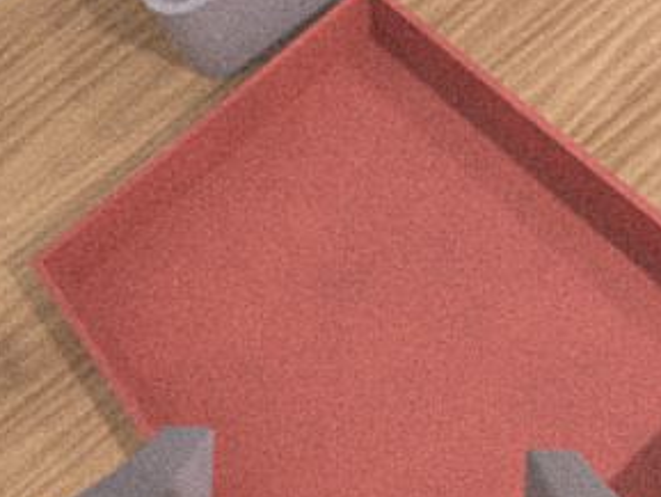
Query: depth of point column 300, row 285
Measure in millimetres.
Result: It's about 456 mm away.
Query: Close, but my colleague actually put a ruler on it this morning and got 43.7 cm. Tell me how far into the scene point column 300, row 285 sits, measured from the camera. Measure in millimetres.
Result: 437 mm, going by the figure you gave.
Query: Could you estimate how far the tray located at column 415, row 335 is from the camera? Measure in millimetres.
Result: Depth: 413 mm.
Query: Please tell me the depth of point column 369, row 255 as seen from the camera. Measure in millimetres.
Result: It's 433 mm away.
